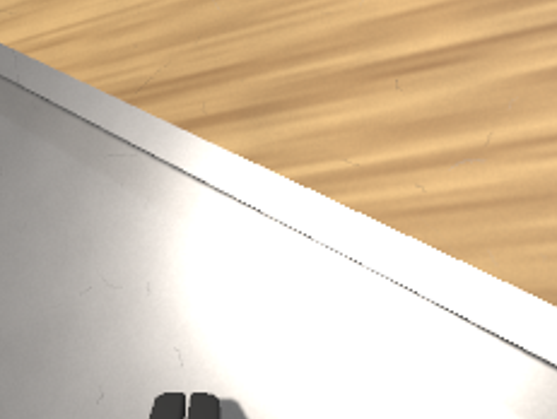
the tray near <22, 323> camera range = 15.1 cm
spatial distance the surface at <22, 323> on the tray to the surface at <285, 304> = 7.2 cm
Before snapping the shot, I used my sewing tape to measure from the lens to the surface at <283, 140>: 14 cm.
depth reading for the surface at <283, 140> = 14 cm
